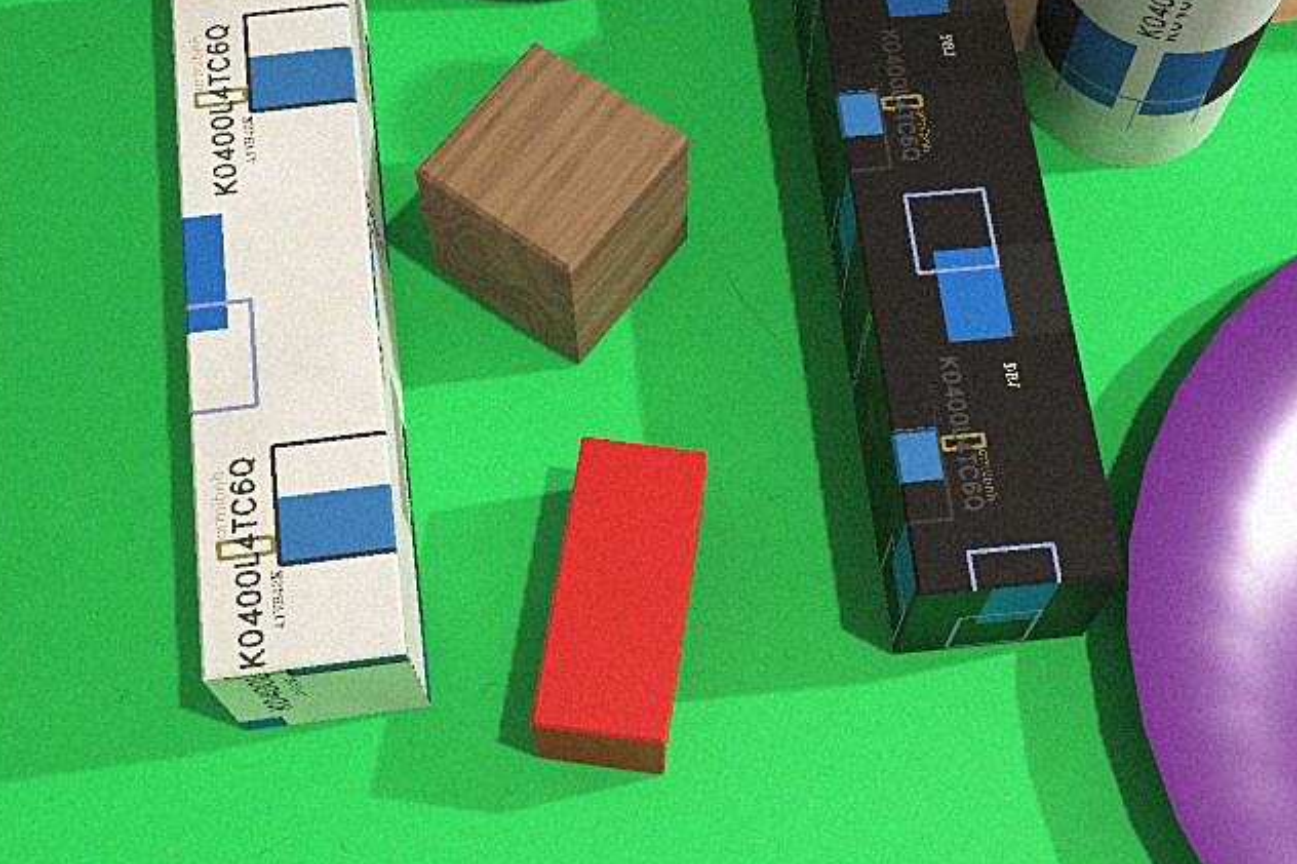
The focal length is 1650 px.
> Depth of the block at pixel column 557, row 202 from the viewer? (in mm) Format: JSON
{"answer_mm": 358}
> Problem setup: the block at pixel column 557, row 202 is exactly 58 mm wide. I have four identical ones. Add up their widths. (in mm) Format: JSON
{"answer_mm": 232}
